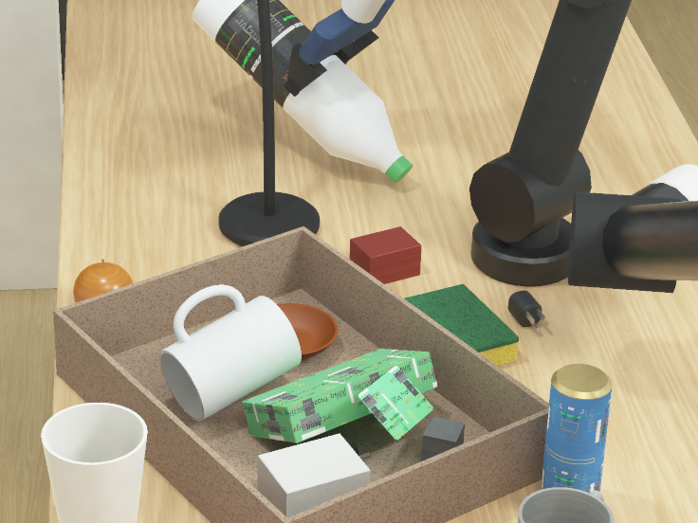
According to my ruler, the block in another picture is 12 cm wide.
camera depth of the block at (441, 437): 186 cm.
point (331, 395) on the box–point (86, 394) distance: 25 cm.
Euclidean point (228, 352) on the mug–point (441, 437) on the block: 22 cm.
